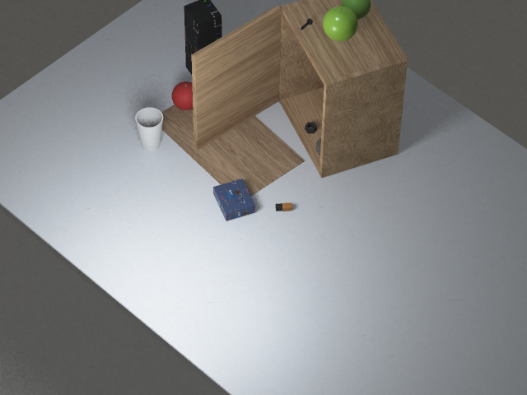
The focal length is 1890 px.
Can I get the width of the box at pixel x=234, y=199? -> 0.08 m
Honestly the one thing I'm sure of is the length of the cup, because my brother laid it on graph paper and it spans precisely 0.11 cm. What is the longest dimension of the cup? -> That 0.11 cm doesn't fit this picture. I'd estimate 0.11 m.
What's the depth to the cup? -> 4.49 m
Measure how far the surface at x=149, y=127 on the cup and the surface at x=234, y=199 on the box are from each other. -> 0.27 m
